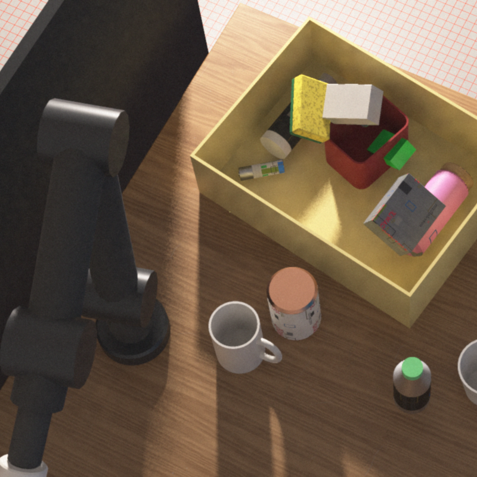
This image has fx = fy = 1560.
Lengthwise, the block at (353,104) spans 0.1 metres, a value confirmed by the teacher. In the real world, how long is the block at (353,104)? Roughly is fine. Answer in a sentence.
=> The span of the block at (353,104) along its longest direction is 0.1 metres.
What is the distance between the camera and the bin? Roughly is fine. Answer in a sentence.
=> The distance from the camera to the bin is 2.8 metres.
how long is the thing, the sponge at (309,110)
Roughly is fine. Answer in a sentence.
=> The overall length of the sponge at (309,110) works out to 0.1 metres.
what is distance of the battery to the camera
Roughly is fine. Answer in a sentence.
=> The z-distance from the camera to the battery is 2.8 metres.
